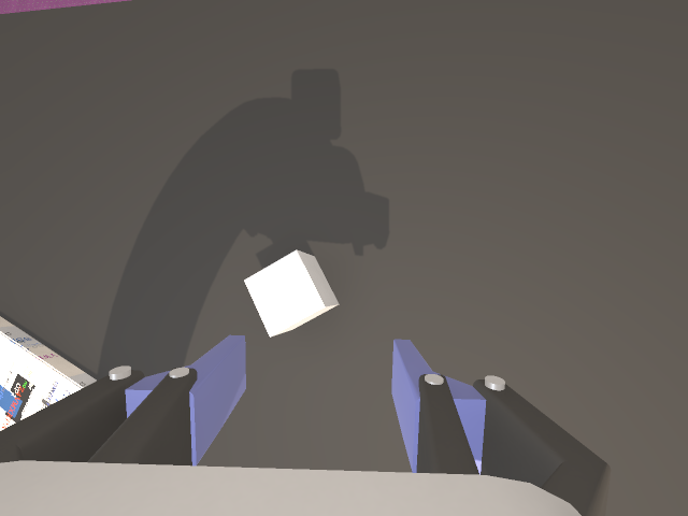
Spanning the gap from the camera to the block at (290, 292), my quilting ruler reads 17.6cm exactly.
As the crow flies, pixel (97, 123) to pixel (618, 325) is 40.4cm.
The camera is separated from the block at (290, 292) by 17.6cm.
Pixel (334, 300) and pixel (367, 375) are 5.2cm apart.
